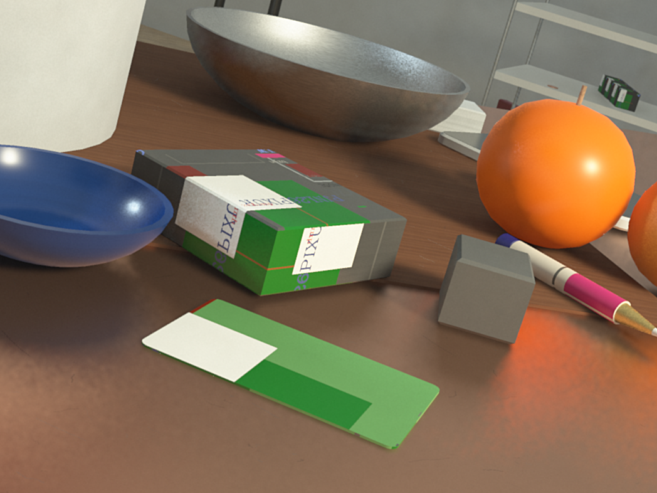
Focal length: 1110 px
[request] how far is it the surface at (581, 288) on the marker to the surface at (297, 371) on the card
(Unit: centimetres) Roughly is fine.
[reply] The distance is about 18 cm.
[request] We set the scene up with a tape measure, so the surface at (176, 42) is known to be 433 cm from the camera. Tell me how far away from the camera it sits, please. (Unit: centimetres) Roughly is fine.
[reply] No need to estimate: it's 433 cm.
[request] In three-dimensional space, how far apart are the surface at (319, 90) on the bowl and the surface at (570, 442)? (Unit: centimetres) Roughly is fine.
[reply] It comes to 31 cm.
